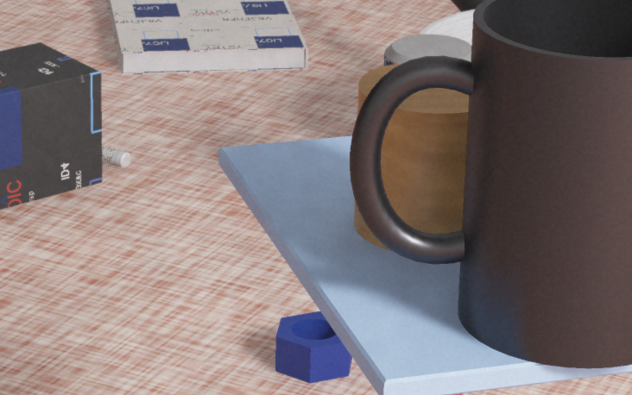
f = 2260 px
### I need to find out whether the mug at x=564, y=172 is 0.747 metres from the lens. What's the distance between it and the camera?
The z-distance from the camera to the mug at x=564, y=172 is 0.673 metres.

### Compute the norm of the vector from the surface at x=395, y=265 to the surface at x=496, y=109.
Taking depth into account, the surface at x=395, y=265 and the surface at x=496, y=109 are 0.101 metres apart.

